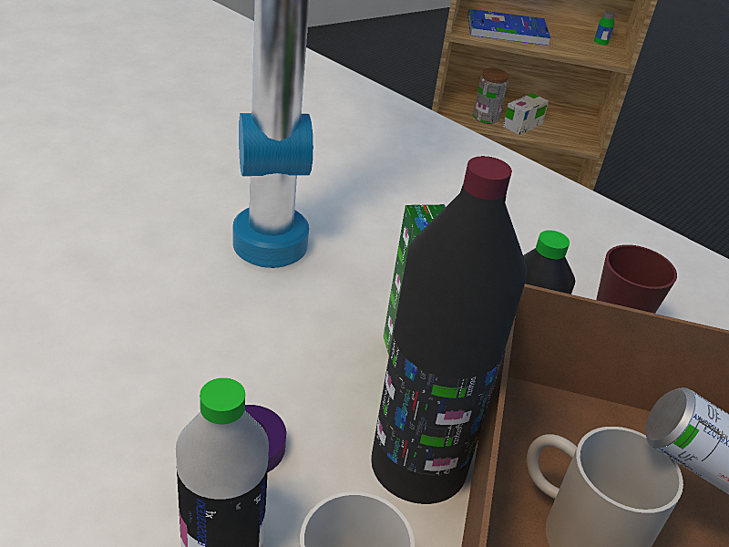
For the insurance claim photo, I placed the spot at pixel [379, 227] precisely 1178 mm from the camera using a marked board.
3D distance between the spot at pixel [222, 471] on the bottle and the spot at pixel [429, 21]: 4160 mm
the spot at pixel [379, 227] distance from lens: 1178 mm
